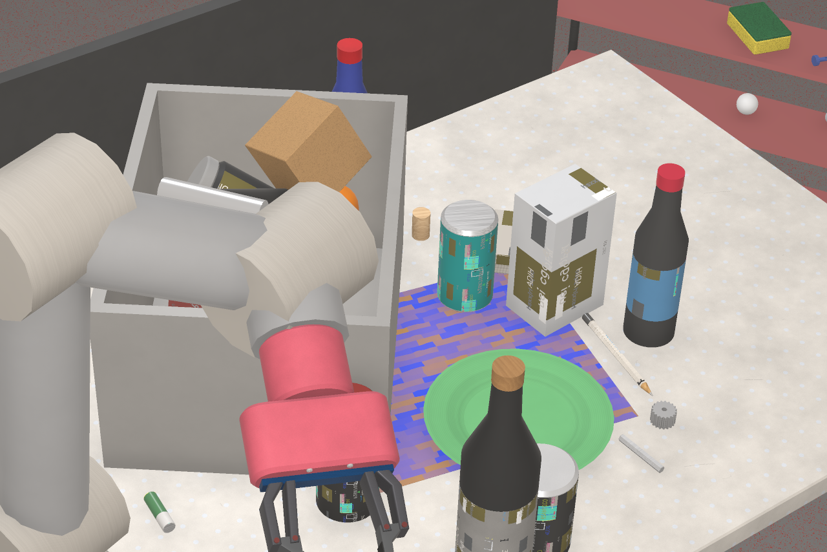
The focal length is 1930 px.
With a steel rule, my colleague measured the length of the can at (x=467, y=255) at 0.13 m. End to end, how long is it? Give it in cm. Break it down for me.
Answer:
Real size = 13.0 cm (given)
There's nothing to calculate: the length is 13.0 cm.
